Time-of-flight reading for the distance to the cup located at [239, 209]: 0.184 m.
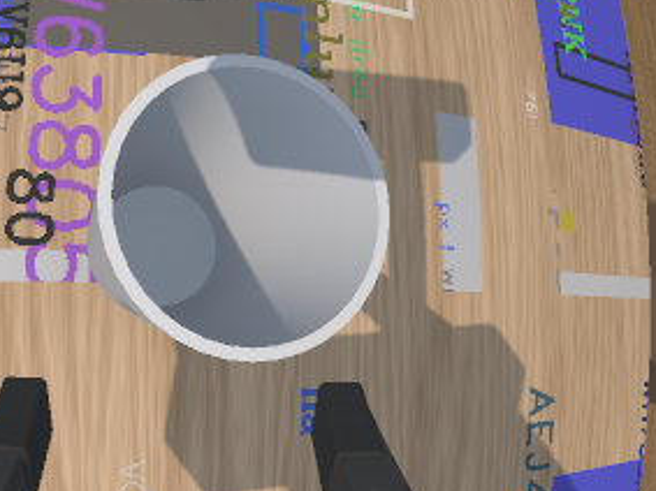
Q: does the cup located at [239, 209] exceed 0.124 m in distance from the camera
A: yes
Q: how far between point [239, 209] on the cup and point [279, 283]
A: 0.033 m
